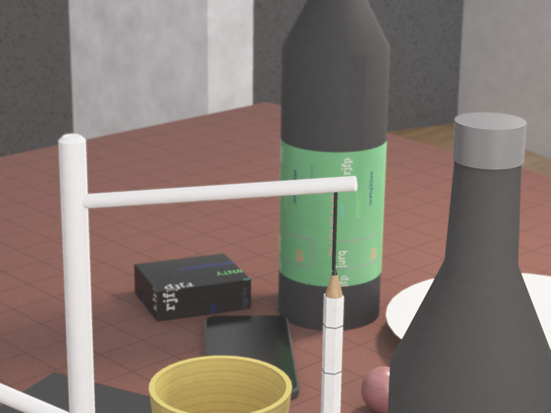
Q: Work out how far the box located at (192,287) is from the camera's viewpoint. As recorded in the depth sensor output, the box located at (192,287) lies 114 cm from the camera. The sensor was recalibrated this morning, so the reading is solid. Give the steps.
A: Distance = 114.0 cm (from the question)
So the depth is 114.0 cm.
